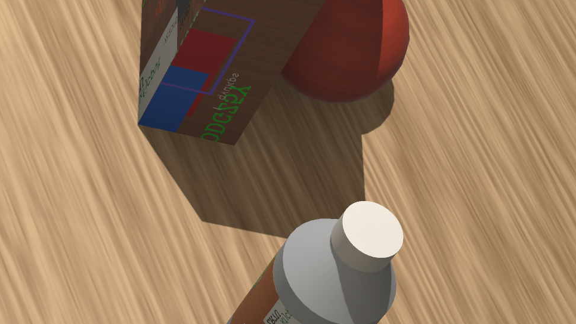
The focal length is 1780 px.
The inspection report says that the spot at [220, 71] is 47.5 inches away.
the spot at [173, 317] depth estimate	46.2 inches
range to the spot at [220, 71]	47.5 inches
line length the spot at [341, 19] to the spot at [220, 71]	4.1 inches
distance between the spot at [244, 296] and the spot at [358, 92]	7.2 inches
